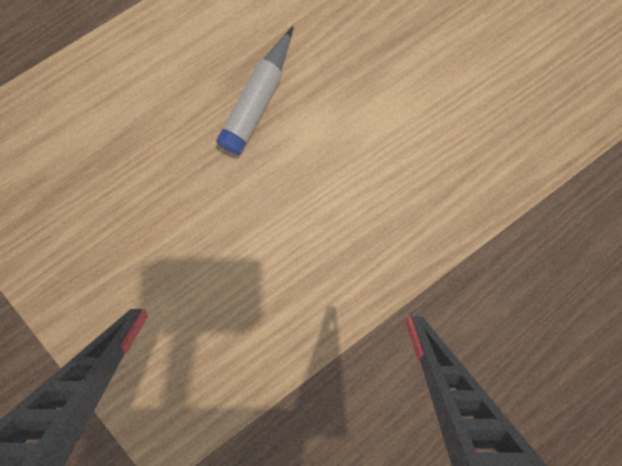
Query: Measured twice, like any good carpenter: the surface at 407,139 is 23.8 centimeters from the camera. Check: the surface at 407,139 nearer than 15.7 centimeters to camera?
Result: no
